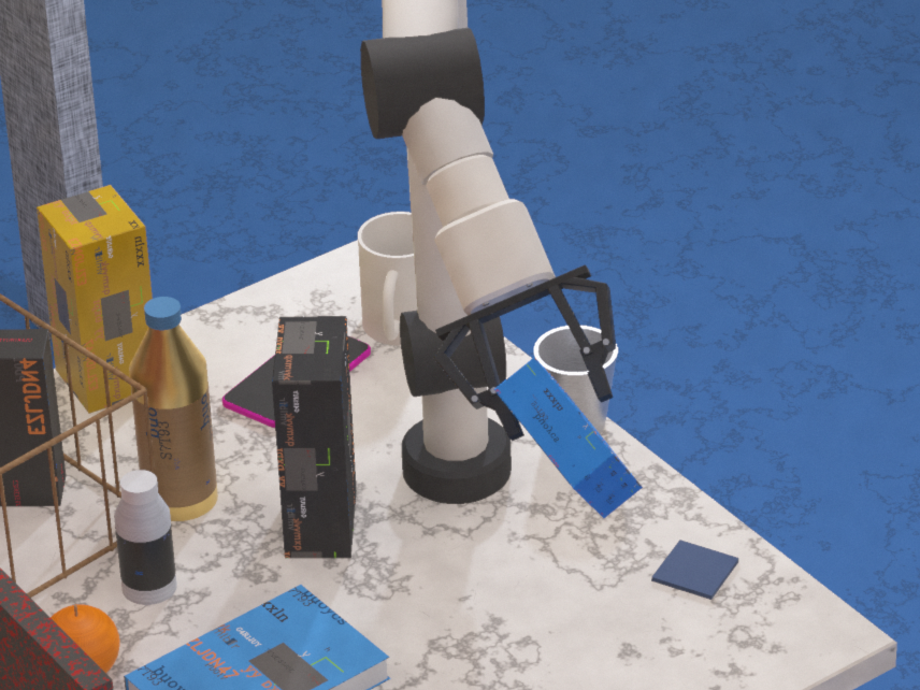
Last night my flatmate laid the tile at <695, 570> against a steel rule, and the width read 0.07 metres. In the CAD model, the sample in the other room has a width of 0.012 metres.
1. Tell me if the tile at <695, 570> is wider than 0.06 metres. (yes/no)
Yes
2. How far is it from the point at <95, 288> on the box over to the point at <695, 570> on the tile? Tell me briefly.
It comes to 0.73 metres.
